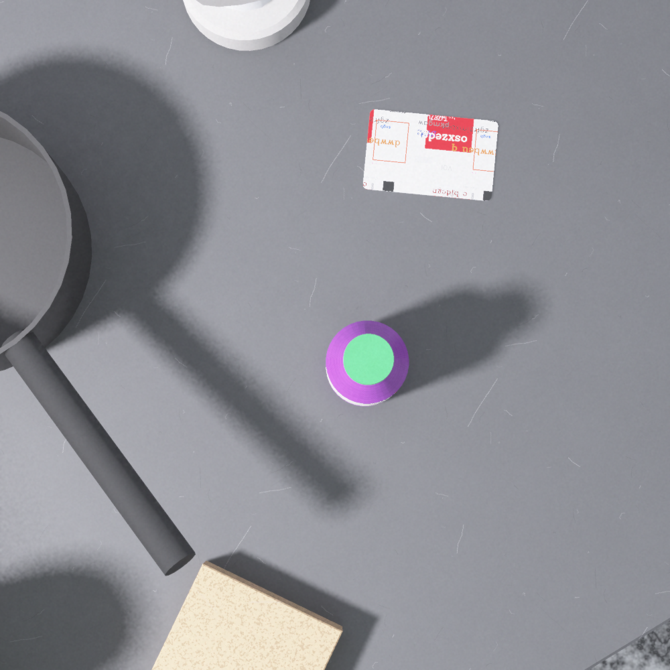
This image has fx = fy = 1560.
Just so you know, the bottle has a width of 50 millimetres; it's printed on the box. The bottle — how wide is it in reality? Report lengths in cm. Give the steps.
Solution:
Physical span = 5.0 cm (as stated)
There's nothing to calculate: the width is 5.0 cm.
